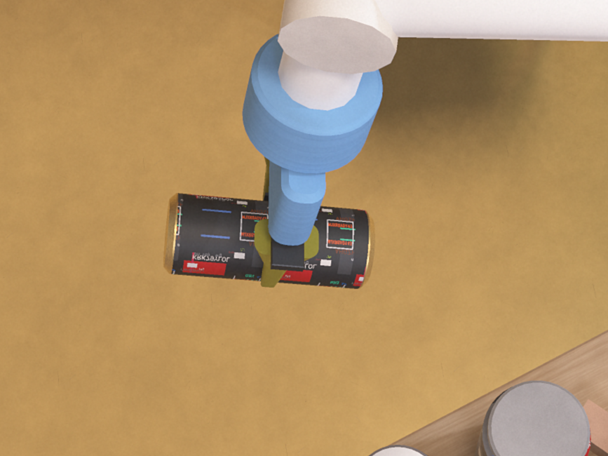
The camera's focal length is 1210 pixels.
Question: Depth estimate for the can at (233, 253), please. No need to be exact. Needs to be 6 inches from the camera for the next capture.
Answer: 30 inches

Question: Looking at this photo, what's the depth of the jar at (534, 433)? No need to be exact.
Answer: 31 inches

